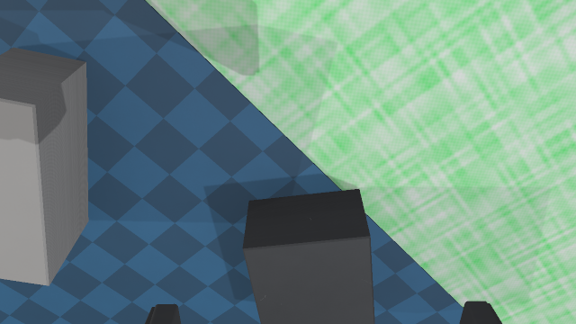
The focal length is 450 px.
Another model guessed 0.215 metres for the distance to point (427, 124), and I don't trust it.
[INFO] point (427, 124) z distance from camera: 0.247 metres.
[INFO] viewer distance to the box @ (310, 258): 0.237 metres.
